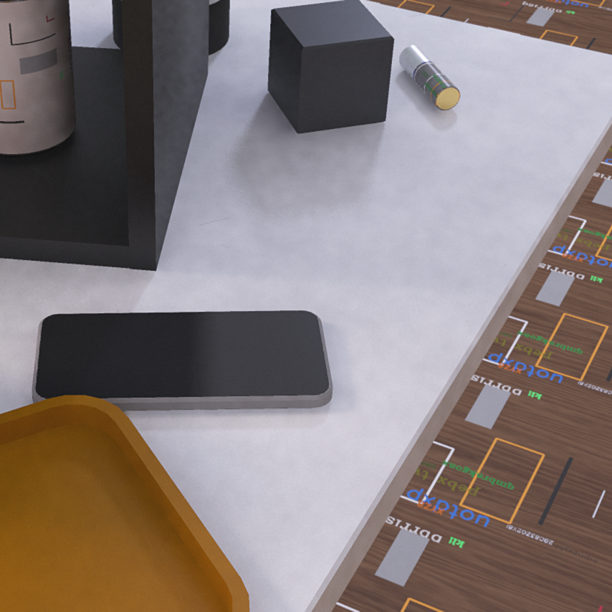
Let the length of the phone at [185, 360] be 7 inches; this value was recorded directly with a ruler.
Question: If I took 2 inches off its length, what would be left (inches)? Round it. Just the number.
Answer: 5

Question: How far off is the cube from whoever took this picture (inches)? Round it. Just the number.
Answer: 39

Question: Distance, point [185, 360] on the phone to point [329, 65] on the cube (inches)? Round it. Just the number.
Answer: 13

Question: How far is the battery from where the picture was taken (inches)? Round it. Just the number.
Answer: 42

